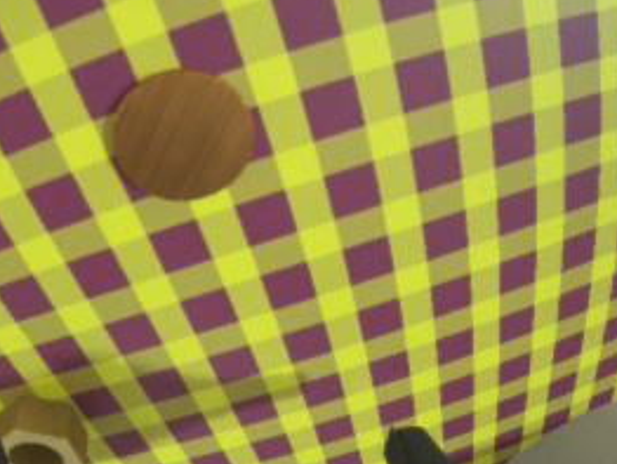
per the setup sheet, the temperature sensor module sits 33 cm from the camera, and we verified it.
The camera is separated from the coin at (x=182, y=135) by 9 cm.
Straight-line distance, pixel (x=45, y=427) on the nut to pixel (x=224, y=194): 6 cm.
